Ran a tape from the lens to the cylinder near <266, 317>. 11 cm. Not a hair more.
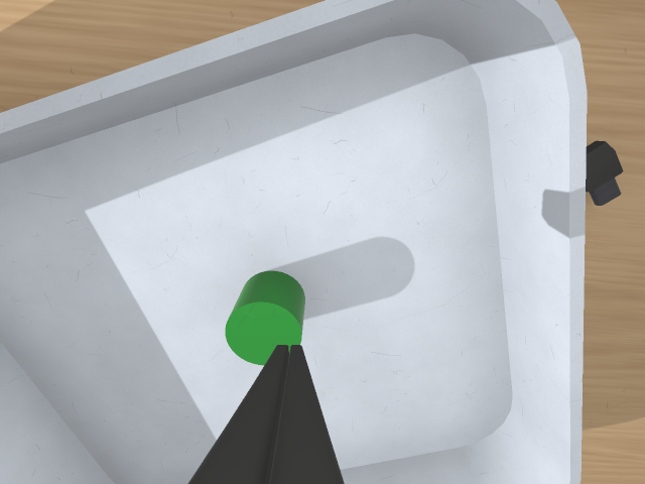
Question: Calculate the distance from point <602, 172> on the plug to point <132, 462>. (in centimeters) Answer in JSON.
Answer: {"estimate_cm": 25.7}

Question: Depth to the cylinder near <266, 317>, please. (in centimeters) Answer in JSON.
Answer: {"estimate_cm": 11}

